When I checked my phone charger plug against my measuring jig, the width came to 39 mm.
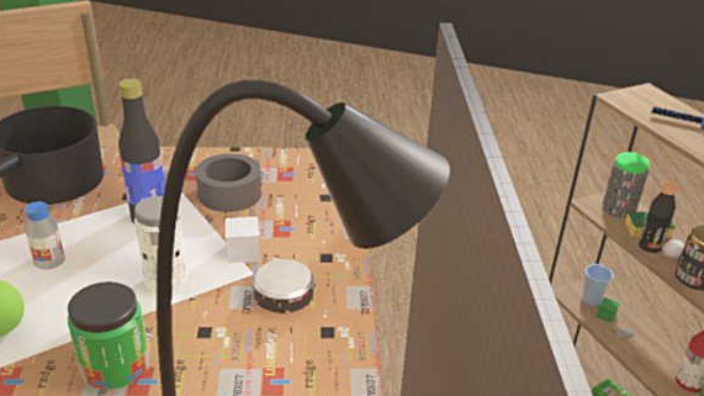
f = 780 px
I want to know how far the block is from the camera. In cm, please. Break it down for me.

Actual size ≈ 4.6 cm
Endpoints: (226, 241), (258, 239)
Size in the image = √((258 − 226)² + (241 − 239)²) = 32 px
Distance from the camera = focal length × actual size ÷ size in the image = 780 × 4.6 ÷ 32 = 112.1 cm
